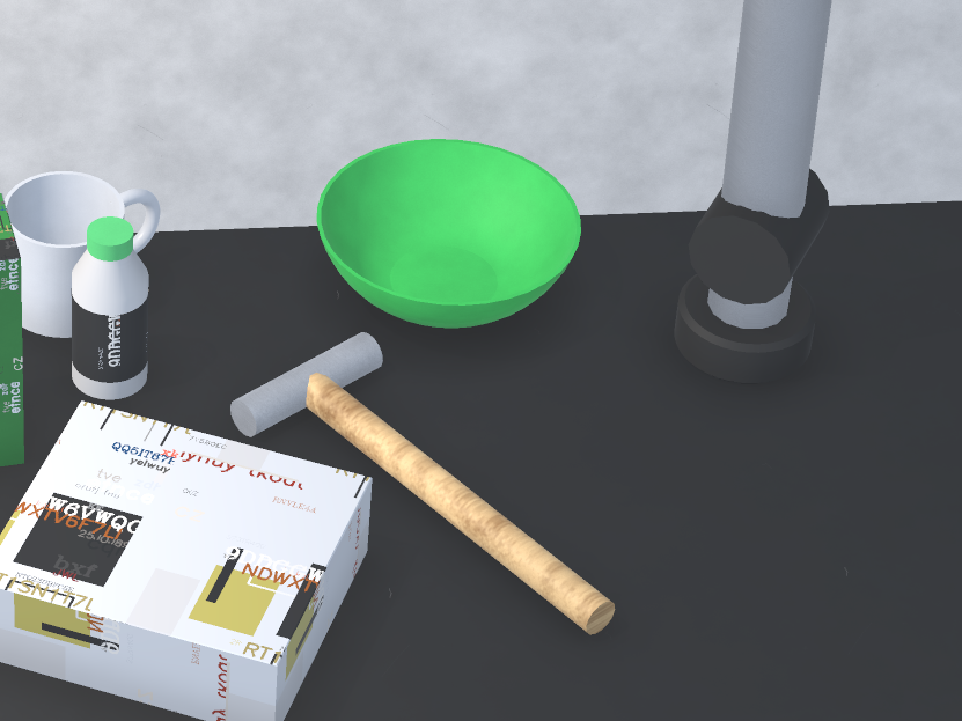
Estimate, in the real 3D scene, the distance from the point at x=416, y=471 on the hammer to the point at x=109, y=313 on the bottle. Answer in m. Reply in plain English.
About 0.22 meters.
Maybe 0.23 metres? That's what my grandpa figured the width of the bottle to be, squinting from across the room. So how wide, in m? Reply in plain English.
I'd put it at 0.05 meters.
